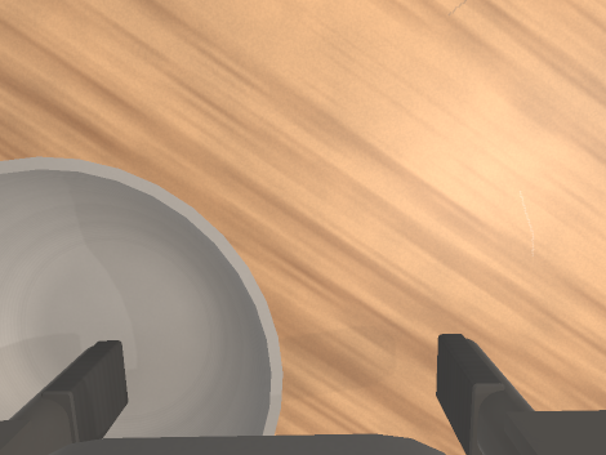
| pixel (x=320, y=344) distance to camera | 137 millimeters |
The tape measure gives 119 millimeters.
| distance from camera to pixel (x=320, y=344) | 119 millimeters |
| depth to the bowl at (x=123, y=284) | 114 millimeters |
